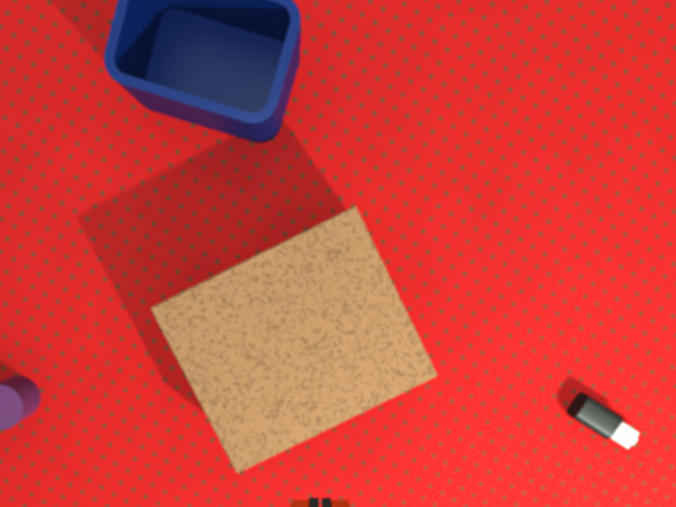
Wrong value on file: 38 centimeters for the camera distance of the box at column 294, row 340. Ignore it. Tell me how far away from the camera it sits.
Somewhere near 31.5 centimeters.
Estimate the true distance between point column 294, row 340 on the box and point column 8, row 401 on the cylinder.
Around 17.5 centimeters.
